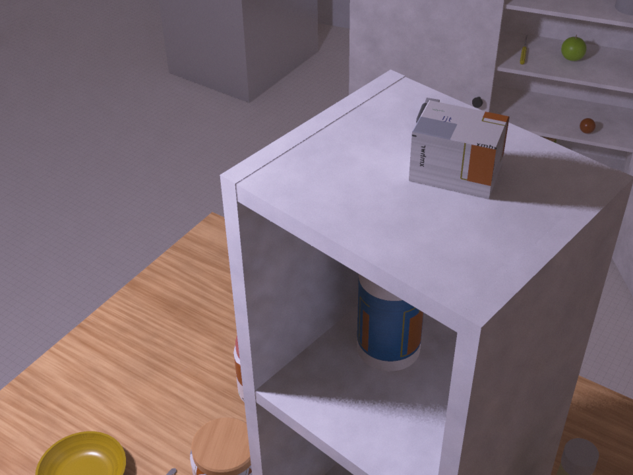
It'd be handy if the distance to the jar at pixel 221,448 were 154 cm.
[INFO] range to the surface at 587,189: 68 cm
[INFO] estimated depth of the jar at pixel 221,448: 101 cm
